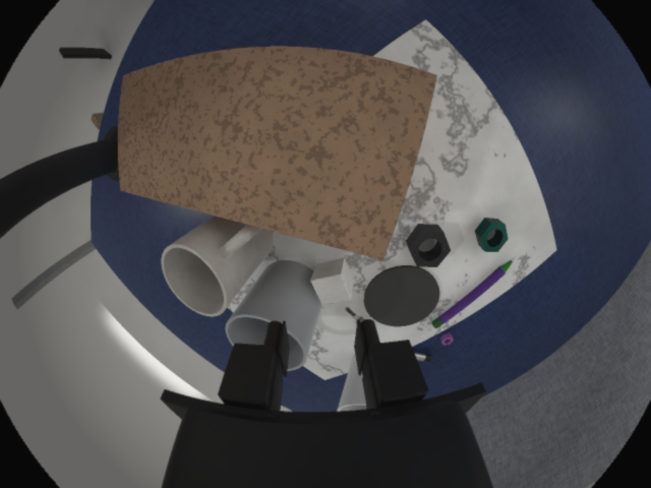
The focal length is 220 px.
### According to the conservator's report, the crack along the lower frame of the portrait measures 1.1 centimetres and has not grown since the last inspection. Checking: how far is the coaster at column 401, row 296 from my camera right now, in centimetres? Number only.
24.9

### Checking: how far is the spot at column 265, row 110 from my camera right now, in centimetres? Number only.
11.1

